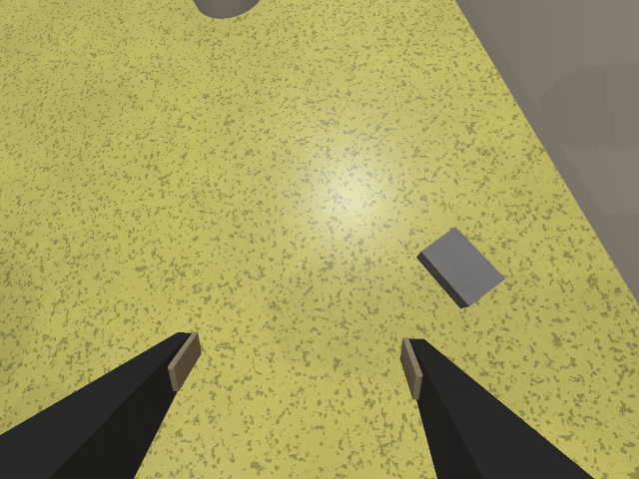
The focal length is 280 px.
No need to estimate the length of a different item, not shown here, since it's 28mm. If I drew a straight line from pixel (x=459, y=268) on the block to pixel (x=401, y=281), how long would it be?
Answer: ~24mm
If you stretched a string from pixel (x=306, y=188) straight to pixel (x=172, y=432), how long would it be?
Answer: ~124mm
